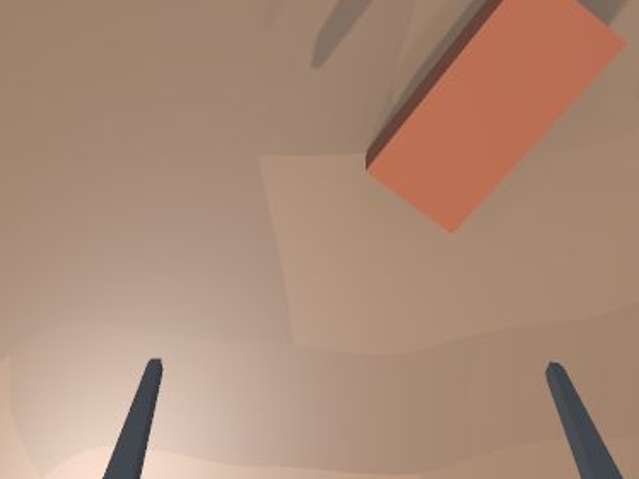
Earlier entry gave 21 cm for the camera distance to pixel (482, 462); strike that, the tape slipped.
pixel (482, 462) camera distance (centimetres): 21.8
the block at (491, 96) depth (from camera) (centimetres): 15.2
